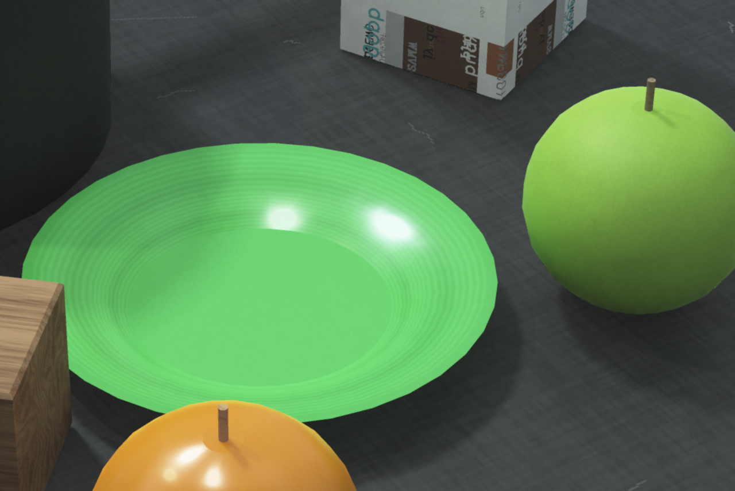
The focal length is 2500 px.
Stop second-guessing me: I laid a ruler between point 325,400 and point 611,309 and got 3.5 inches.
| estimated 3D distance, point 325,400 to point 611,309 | 3.5 inches. |
